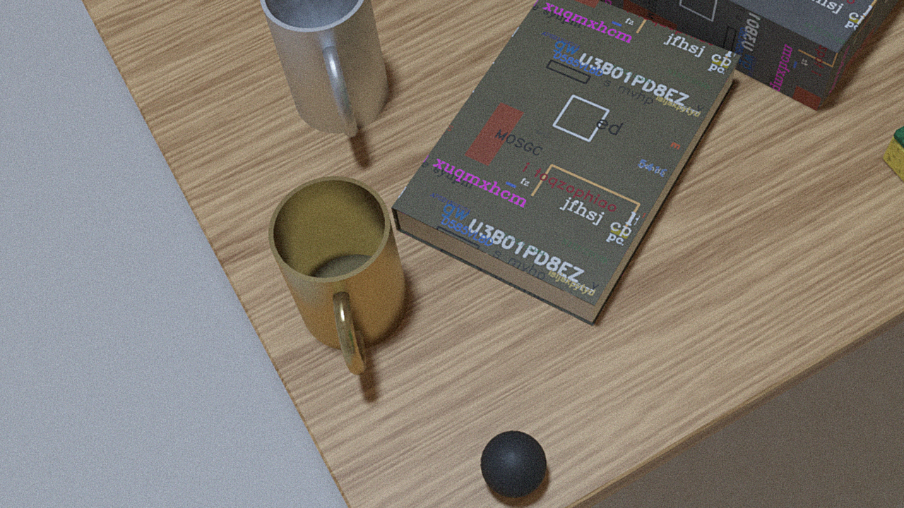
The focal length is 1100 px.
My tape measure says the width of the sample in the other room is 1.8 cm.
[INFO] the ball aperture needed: 3.9 cm
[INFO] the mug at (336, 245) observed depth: 74.1 cm
